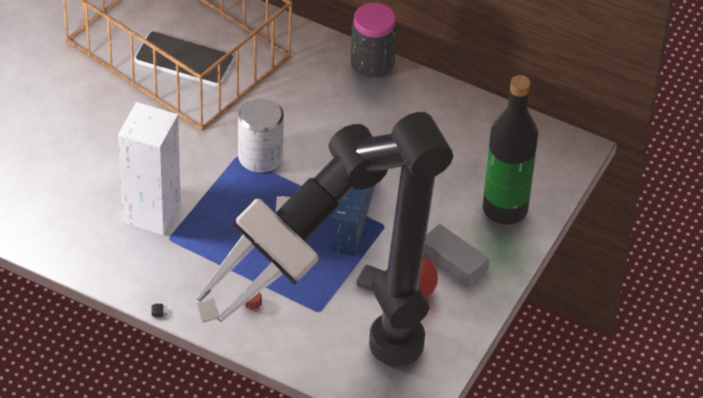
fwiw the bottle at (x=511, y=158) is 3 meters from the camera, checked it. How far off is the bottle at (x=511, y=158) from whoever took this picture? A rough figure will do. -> 3 meters
